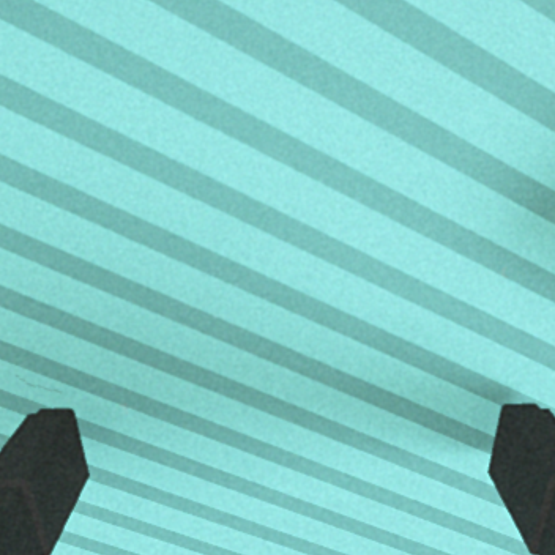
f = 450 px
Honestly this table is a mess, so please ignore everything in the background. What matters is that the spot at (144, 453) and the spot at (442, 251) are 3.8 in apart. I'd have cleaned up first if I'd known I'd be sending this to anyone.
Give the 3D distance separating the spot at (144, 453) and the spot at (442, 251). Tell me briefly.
Measured in 3D, the distance from the spot at (144, 453) to the spot at (442, 251) is 3.8 in.

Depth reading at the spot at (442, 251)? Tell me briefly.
The camera sees the spot at (442, 251) at a depth of 3.9 in.

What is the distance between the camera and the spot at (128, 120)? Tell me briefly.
The spot at (128, 120) is at a depth of 3.5 in.

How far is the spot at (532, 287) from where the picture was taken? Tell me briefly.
The camera is separated from the spot at (532, 287) by 4.1 in.

